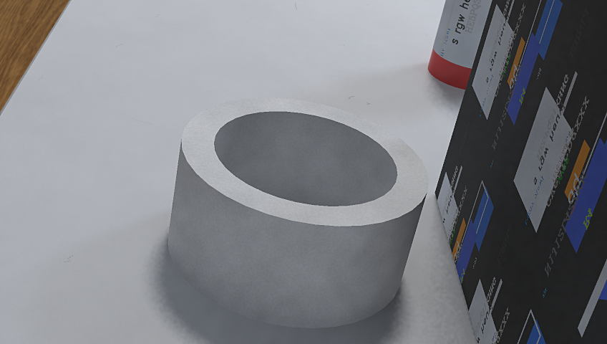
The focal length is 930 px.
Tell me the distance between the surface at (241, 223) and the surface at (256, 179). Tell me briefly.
Around 0.084 m.
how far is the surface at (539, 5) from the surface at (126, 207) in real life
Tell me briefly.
It's about 0.193 m.
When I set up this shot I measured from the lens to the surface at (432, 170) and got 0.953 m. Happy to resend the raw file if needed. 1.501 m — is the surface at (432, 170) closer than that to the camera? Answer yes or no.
yes
